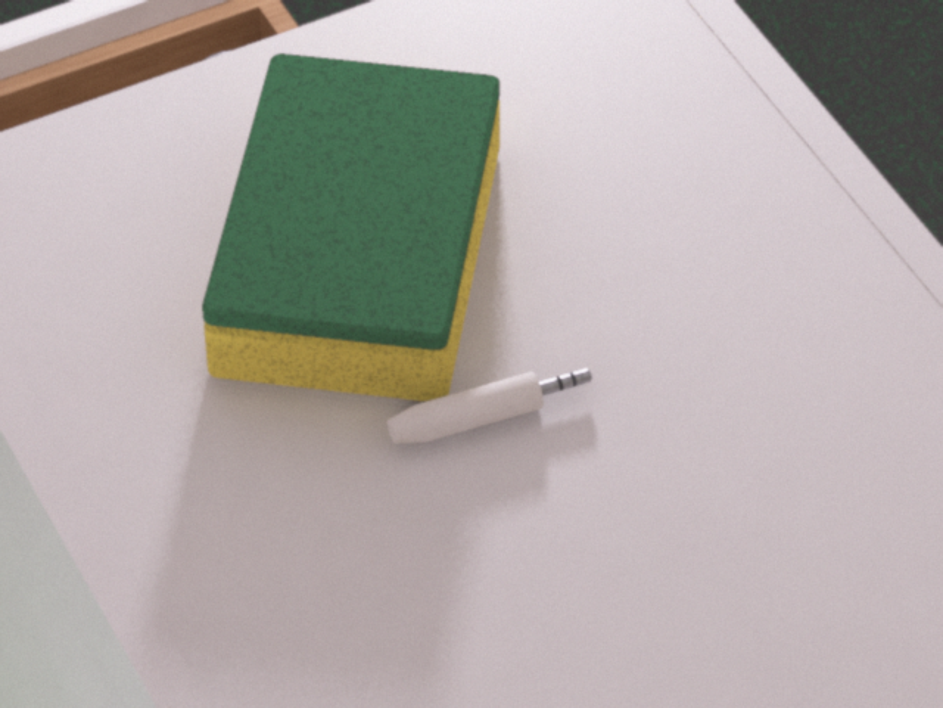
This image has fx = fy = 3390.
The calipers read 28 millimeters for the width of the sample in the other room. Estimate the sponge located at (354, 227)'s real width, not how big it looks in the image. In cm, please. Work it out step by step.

Distance from the camera ≈ 83.6 cm
Endpoints: (232, 201), (478, 251)
Apparent size = √((478 - 232)² + (251 - 201)²) = 251 px
True size = distance from the camera × apparent size / focal length = 83.6 × 251 / 3390 = 6.2 cm
